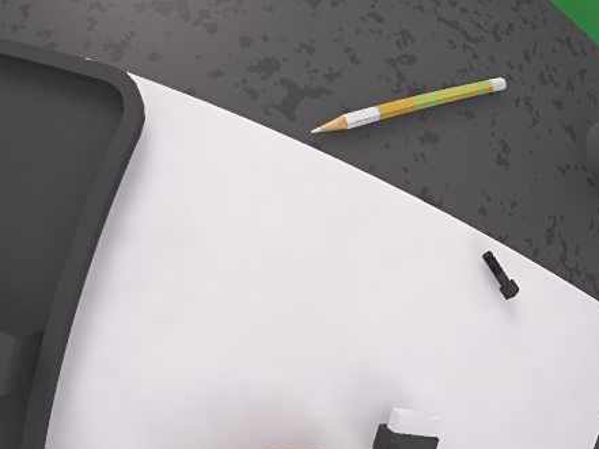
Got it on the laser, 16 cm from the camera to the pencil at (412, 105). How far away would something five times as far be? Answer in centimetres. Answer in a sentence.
That comes to 80 cm.
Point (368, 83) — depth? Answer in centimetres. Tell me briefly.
16 cm.
